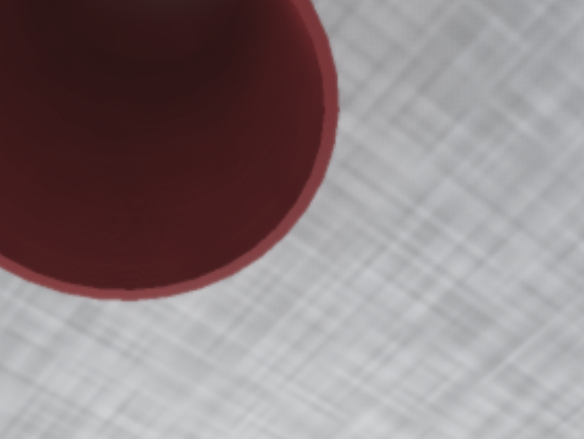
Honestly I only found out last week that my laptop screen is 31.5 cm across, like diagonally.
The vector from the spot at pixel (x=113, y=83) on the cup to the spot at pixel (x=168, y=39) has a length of 2.5 cm.
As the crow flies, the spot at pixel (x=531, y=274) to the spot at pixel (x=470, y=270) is 2.4 cm.
